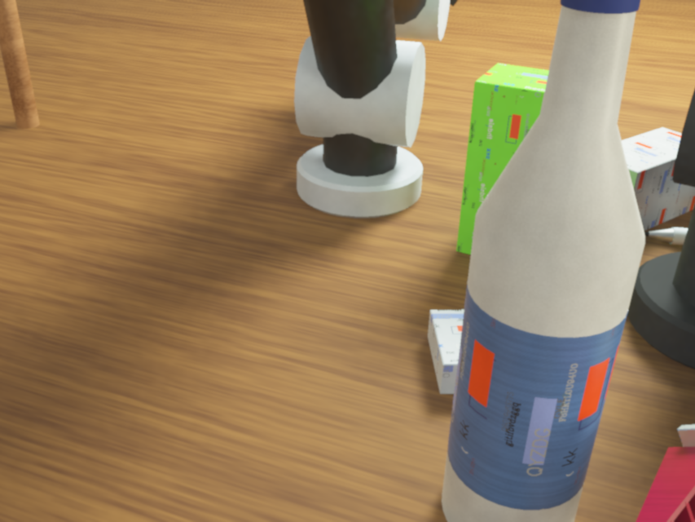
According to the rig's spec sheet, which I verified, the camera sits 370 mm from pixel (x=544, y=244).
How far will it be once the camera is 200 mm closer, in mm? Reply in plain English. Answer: That comes to 170 mm.
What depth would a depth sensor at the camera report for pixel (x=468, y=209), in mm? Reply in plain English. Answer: The depth is 794 mm.
